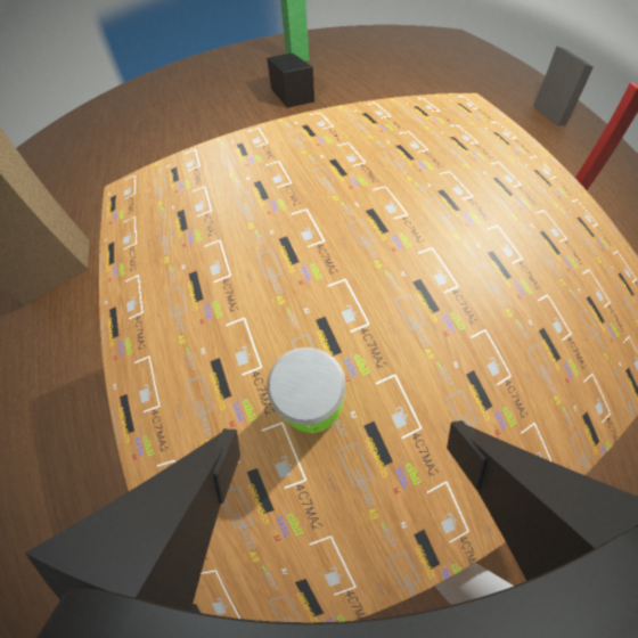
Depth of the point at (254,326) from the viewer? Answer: 433 mm
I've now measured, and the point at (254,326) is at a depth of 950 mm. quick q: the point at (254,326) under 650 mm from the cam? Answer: nope
